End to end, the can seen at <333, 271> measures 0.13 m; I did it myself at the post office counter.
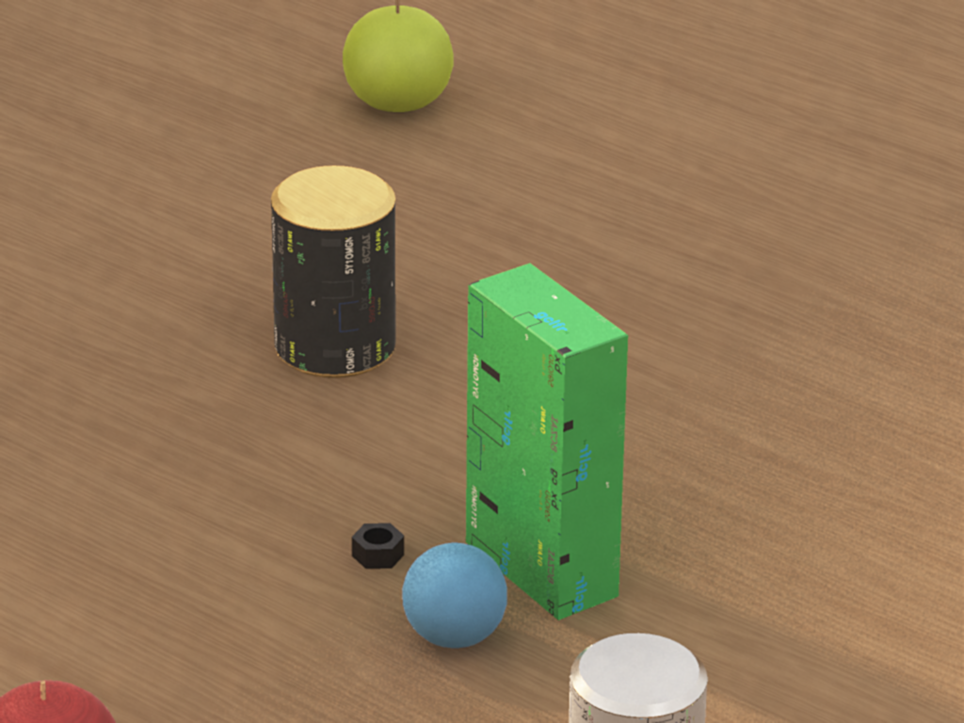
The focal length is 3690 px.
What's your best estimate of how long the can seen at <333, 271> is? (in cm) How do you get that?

True span ≈ 13.0 cm (your figure)
No estimate is needed, so the answer is 13.0 cm.
